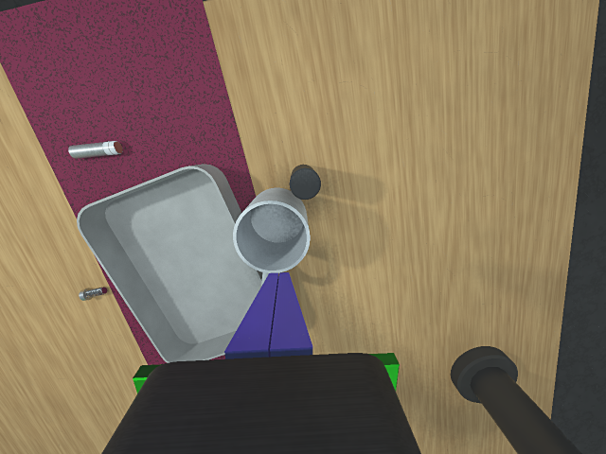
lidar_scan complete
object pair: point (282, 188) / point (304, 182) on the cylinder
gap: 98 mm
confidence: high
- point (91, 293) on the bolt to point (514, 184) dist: 756 mm.
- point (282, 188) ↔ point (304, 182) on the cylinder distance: 98 mm.
